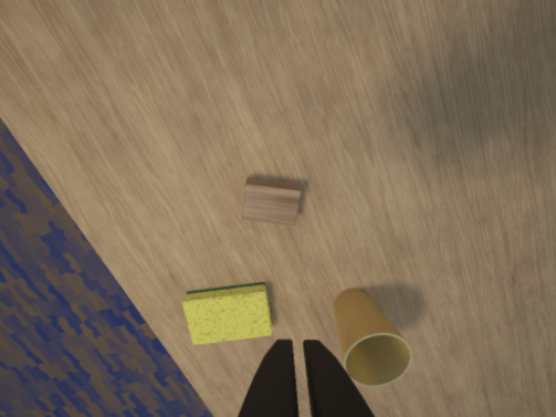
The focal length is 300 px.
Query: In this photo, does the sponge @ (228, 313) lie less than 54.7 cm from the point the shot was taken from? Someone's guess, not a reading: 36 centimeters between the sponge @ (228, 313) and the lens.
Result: Yes.
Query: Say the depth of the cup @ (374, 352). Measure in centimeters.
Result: Approximately 36.8 cm.
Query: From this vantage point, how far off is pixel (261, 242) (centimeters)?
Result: Approximately 37.6 cm.
